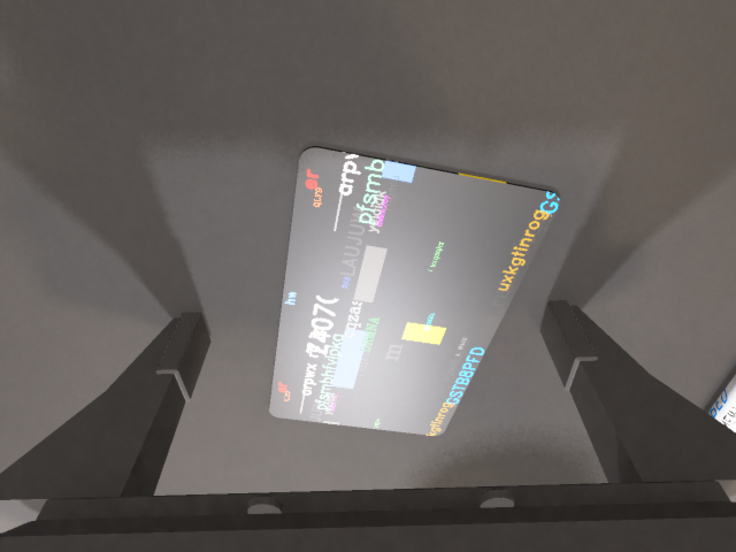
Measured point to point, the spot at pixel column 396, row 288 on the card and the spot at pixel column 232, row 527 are 61 mm apart.
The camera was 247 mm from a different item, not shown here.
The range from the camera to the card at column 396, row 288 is 110 mm.
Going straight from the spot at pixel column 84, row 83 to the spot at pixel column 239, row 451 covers 115 mm.
